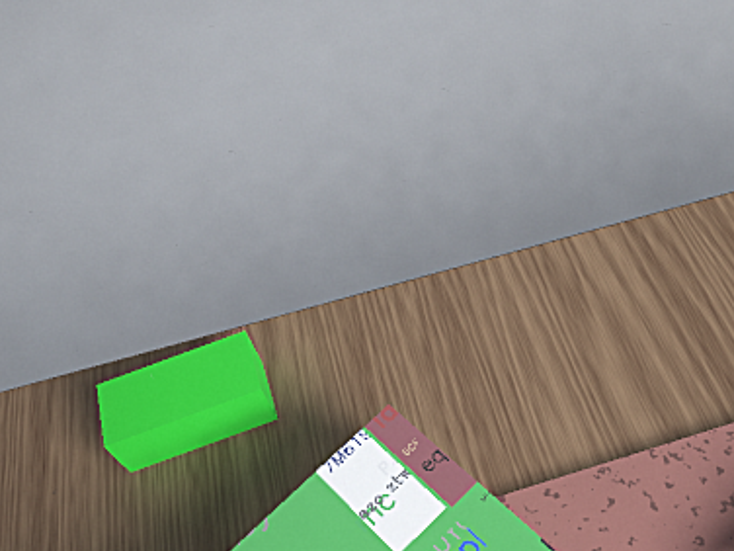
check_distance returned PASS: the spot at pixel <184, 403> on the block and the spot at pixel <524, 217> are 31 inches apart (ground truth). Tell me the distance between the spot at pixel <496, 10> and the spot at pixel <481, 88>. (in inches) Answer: about 6.6 inches
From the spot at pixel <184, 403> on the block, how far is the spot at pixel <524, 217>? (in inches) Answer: 31 inches
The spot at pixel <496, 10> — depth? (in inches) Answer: about 48.3 inches
